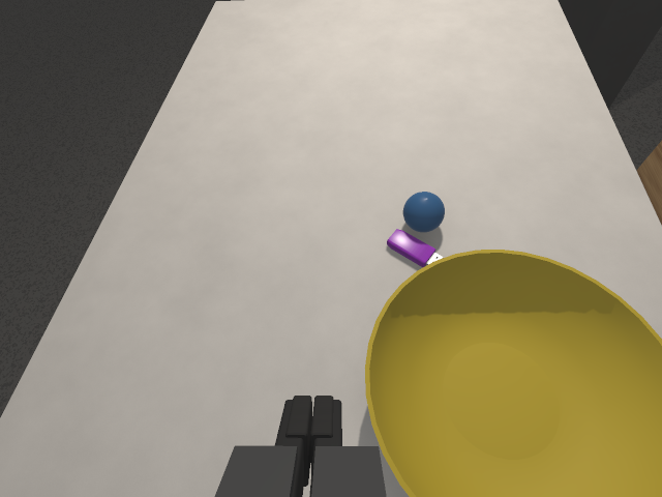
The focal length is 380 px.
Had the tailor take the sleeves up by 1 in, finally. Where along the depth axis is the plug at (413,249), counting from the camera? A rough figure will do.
~13 in
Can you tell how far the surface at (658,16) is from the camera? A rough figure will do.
~45 in
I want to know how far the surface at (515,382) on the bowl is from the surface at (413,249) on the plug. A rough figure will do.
~5 in
